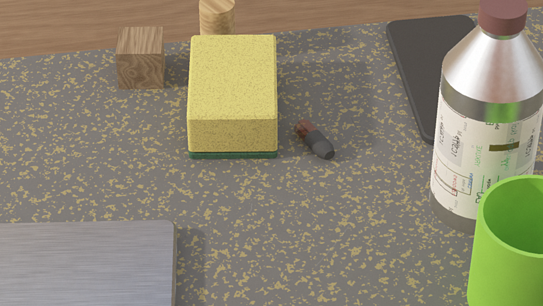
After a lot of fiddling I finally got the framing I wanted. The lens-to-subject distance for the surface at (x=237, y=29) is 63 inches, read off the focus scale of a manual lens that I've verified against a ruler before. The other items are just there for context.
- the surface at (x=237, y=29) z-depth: 63 inches.
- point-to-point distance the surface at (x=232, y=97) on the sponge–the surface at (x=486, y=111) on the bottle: 8.3 inches.
